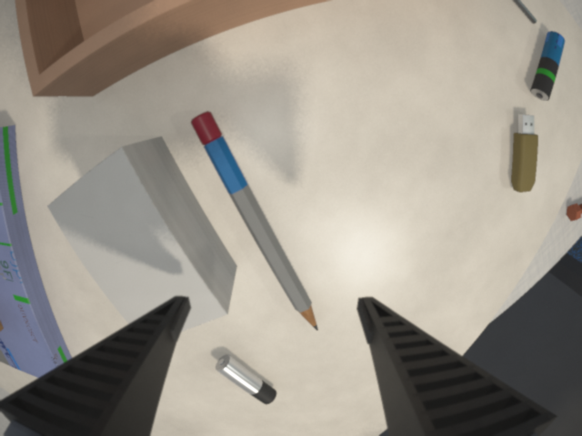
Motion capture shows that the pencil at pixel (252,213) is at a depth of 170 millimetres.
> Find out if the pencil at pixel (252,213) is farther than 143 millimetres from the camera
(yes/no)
yes
